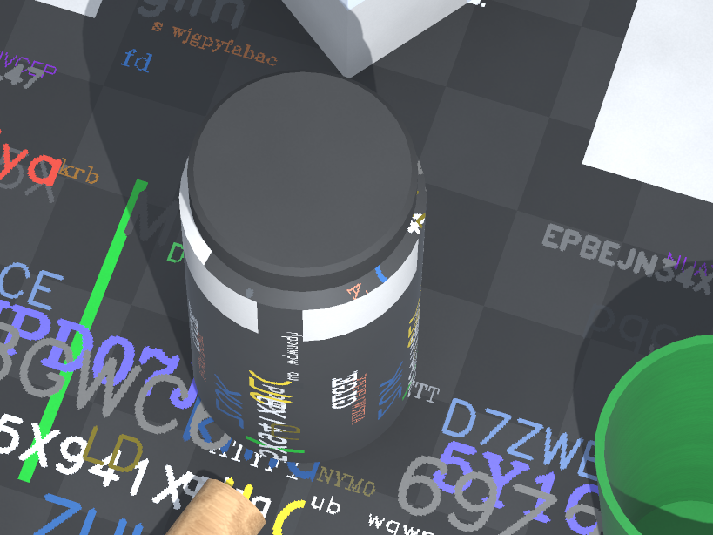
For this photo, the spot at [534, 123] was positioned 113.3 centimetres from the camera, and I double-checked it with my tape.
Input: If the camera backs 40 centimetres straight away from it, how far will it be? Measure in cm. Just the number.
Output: 153.3
